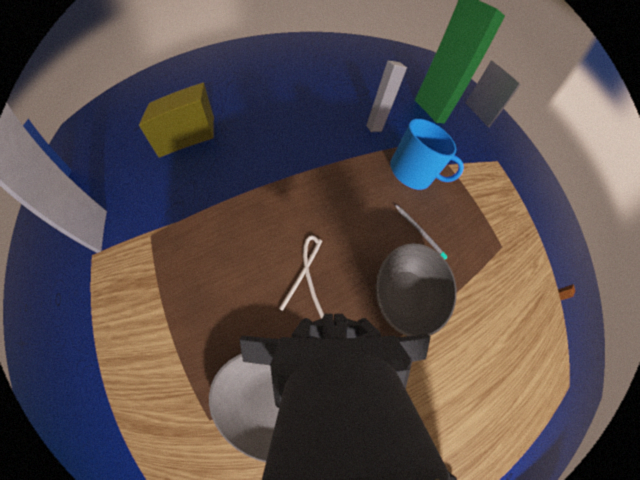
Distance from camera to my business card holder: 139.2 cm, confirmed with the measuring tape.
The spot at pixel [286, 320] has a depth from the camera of 25.6 cm.
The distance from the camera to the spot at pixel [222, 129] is 132.6 cm.
